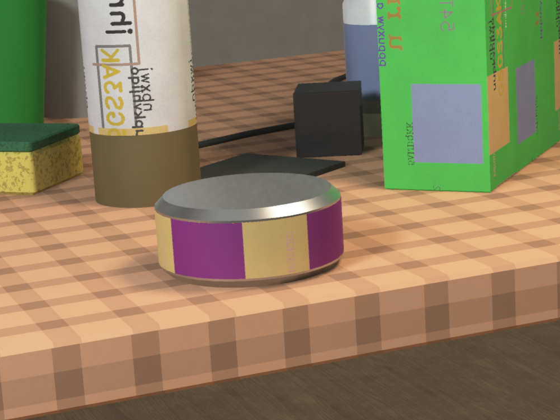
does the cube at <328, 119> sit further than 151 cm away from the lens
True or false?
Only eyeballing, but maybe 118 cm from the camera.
false
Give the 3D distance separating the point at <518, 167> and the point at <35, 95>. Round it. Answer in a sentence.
Measured point to point, the point at <518, 167> and the point at <35, 95> are 38 cm apart.
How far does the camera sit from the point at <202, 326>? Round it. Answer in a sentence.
The camera sees the point at <202, 326> at a depth of 65 cm.
